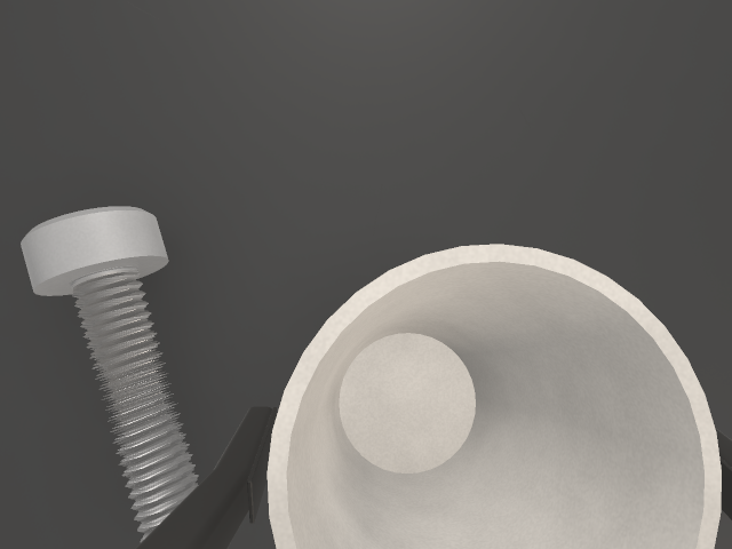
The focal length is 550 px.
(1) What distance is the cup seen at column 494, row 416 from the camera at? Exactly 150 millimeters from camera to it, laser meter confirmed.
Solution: 150 millimeters
